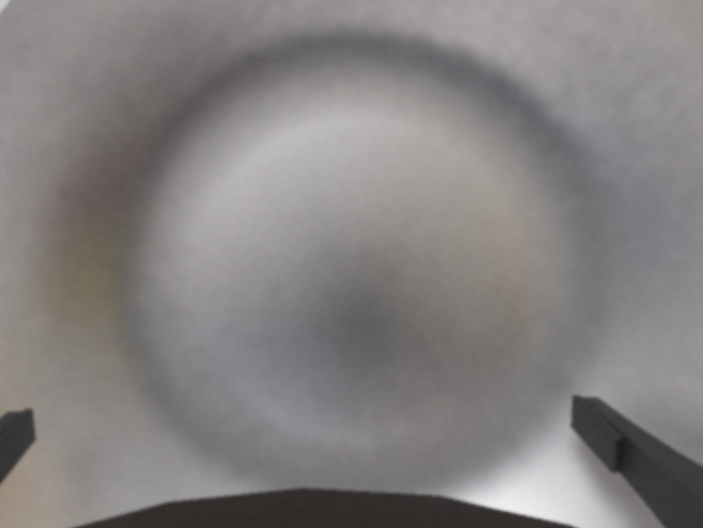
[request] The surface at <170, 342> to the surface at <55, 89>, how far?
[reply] 0.063 m
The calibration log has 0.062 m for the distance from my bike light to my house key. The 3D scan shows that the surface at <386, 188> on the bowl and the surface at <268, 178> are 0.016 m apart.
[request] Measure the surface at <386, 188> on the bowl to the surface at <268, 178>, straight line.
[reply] 0.016 m
